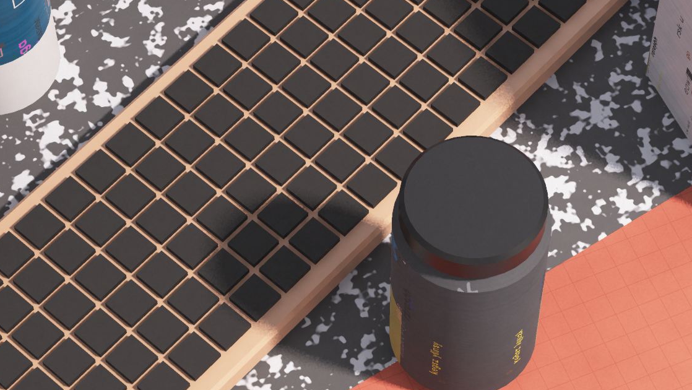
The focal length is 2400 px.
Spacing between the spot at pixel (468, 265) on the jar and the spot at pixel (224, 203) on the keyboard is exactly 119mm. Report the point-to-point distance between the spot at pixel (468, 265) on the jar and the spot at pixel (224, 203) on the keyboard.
119mm

